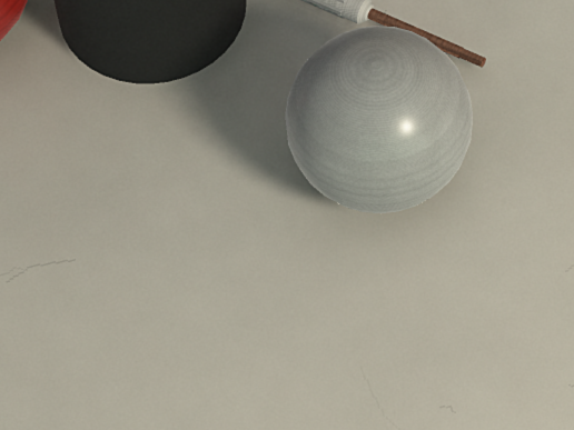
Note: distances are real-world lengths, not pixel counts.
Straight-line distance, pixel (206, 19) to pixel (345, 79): 8.8cm.
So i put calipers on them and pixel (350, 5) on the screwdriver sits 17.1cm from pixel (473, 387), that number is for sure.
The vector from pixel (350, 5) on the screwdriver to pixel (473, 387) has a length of 17.1cm.
